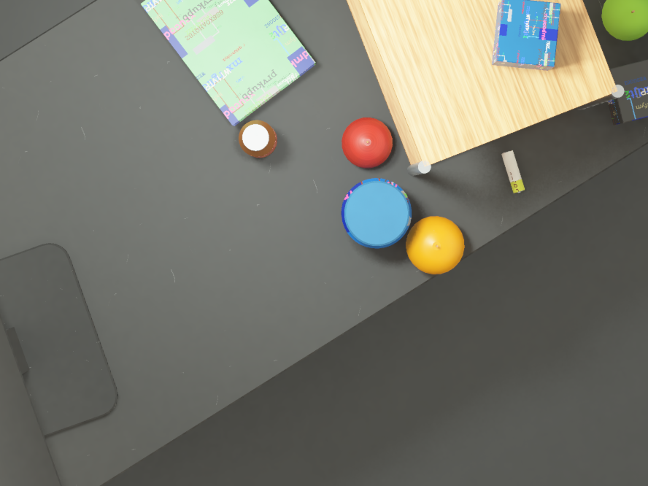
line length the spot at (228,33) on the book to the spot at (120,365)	1.4 ft.
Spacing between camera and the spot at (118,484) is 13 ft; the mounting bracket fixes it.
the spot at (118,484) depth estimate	13 ft.
